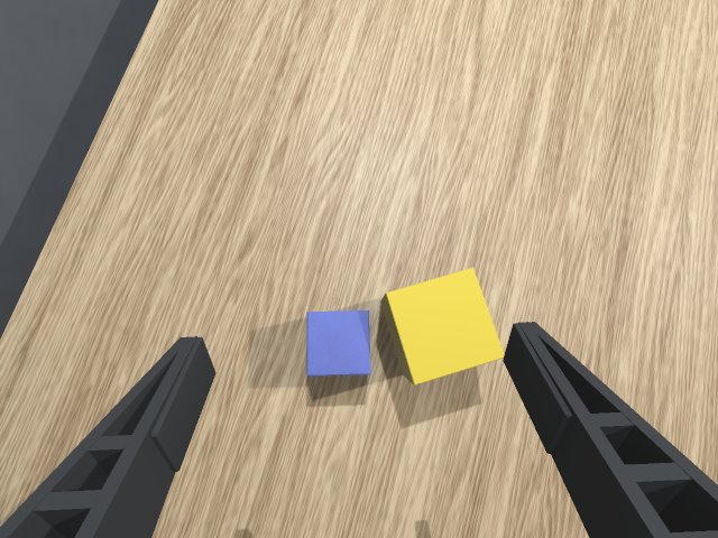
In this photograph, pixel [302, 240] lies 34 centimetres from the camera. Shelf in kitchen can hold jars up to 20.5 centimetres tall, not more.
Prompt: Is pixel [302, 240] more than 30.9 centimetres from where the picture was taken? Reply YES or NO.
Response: YES

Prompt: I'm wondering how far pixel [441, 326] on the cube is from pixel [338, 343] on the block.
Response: 7.9 centimetres

